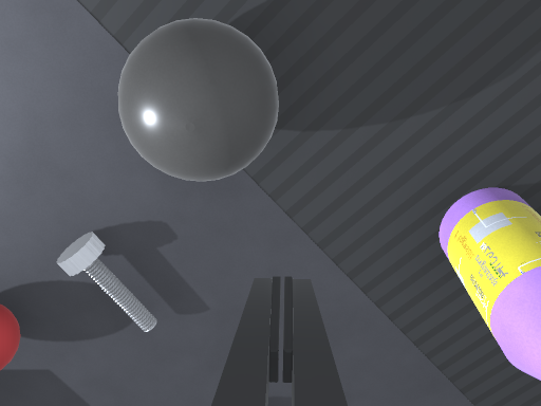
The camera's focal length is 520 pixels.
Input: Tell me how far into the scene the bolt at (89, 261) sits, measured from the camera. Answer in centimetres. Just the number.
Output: 26.8
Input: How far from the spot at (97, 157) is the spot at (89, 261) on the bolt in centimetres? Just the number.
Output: 5.4
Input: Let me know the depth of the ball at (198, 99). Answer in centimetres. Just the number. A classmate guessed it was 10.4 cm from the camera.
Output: 18.7
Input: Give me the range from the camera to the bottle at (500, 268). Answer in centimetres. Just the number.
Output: 22.6
